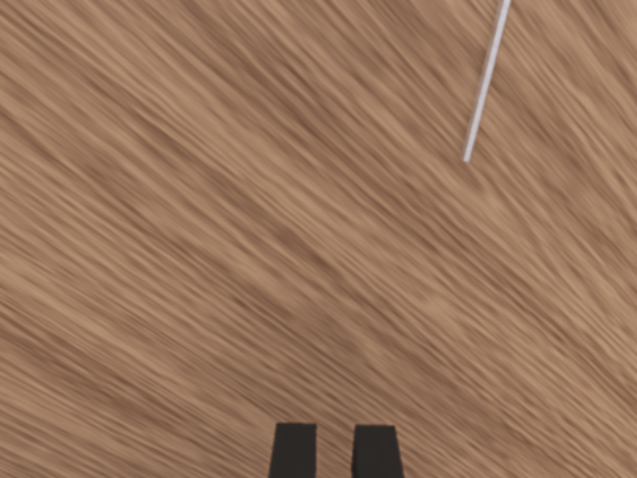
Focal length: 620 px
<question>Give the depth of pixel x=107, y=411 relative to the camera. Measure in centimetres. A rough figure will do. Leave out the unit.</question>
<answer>26</answer>
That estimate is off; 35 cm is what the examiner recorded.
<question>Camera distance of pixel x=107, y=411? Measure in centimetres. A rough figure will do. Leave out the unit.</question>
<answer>35</answer>
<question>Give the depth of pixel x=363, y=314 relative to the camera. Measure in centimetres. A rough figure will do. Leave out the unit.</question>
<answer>31</answer>
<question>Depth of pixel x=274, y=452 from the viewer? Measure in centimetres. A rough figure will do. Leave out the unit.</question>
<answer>14</answer>
